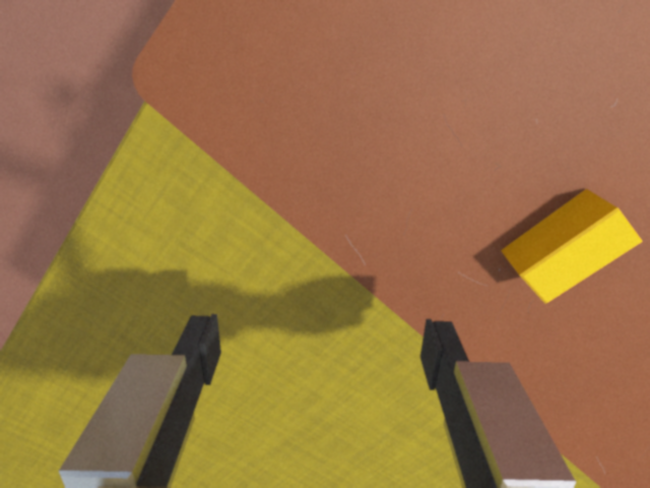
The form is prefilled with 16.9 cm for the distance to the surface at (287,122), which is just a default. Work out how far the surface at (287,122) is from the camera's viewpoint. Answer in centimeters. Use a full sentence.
The z-distance from the camera to the surface at (287,122) is 19.1 cm.
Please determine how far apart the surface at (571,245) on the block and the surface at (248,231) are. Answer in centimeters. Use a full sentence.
The direct distance between the surface at (571,245) on the block and the surface at (248,231) works out to 15.3 cm.
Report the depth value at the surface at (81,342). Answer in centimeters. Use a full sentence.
The z-distance from the camera to the surface at (81,342) is 25.4 cm.
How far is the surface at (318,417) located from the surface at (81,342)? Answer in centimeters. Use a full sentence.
The Euclidean distance from the surface at (318,417) to the surface at (81,342) measures 15.6 cm.
